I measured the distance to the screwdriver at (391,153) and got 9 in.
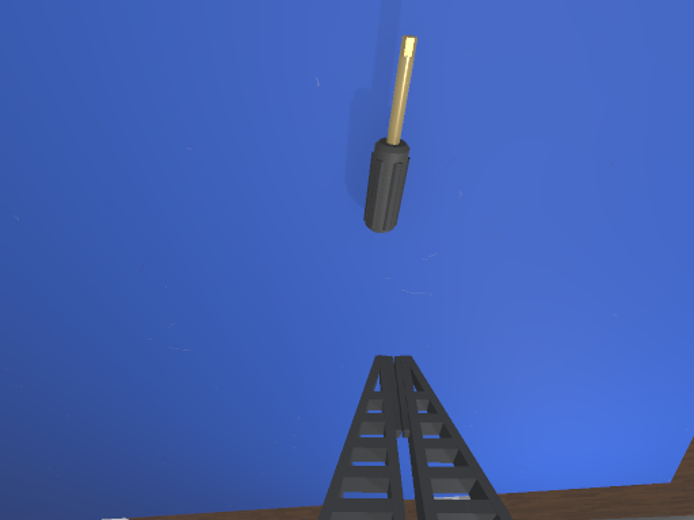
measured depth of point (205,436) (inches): 24
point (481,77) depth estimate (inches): 9
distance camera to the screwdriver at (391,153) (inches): 9
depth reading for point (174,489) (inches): 32
